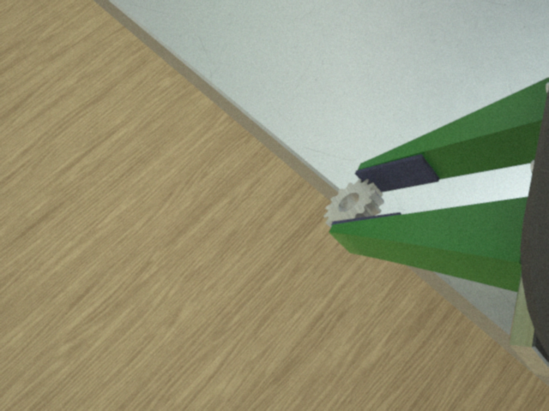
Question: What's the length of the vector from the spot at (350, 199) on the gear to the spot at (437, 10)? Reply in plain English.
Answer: ~24.8 cm

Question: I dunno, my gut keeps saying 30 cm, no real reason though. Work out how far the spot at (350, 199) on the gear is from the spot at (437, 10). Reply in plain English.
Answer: roughly 24.8 cm

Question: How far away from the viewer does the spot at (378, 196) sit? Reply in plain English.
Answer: It's roughly 19.3 cm from the lens.

